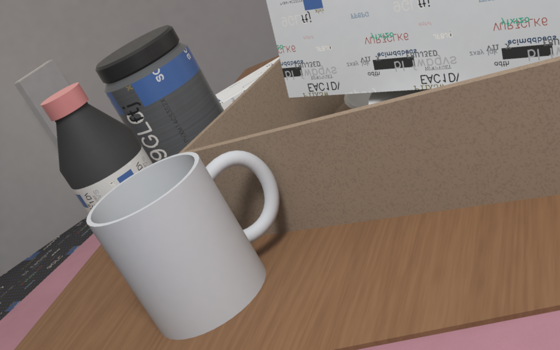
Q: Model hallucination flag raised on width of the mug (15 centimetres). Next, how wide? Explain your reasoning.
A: Depth ~ 48.3 cm
Endpoints: (128, 283), (276, 182)
Size in pixels = sqrt((276 - 128)**2 + (283 - 182)**2) = 179 px
Focal length ~ 770 px
Physical size = depth * size in pixels / focal length = 48.3 * 179 / 770 = 11.2 cm
